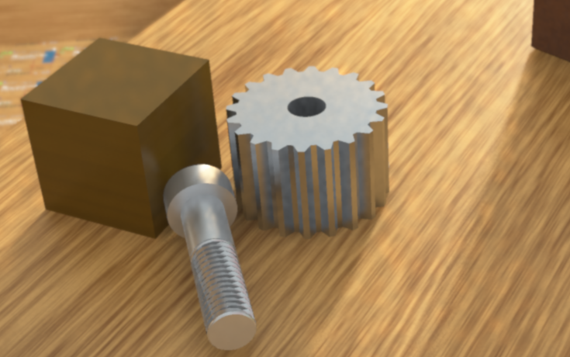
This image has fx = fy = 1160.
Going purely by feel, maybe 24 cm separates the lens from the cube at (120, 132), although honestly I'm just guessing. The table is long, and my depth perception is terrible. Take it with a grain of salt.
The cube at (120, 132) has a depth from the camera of 25 cm.
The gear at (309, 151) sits 24.9 cm from the camera.
